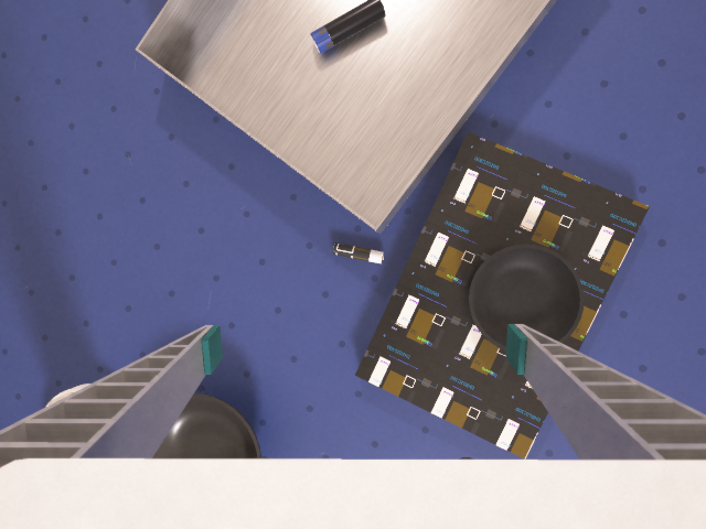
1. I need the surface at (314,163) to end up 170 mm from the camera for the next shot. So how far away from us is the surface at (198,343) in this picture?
Around 152 mm.
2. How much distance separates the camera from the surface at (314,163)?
405 mm from the camera.
